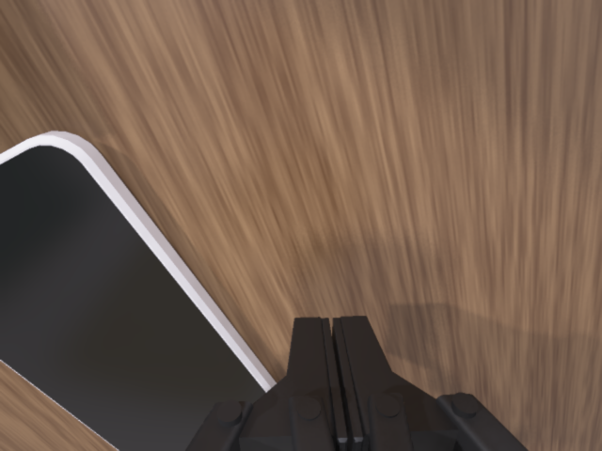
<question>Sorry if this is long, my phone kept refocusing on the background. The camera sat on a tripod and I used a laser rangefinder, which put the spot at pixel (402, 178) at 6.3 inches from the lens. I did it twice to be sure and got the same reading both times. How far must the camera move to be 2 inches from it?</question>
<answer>4.3 inches</answer>
